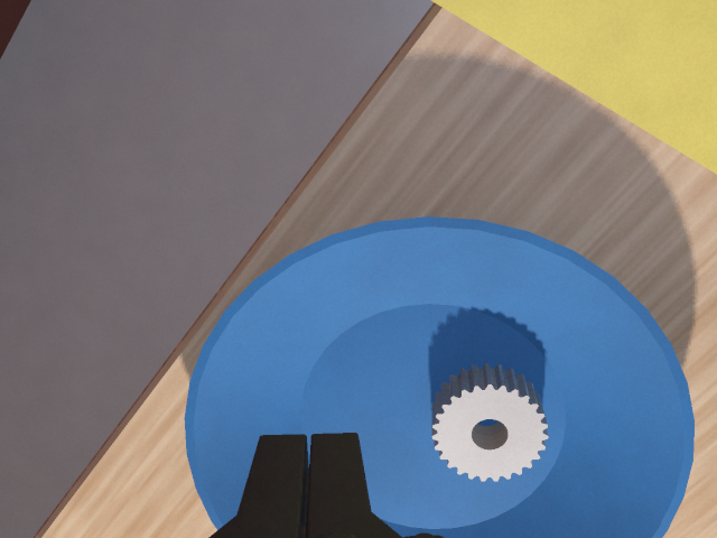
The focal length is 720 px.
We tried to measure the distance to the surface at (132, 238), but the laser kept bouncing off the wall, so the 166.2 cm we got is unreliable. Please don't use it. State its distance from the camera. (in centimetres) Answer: approximately 94.2 cm
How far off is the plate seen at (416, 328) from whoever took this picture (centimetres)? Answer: approximately 23.5 cm
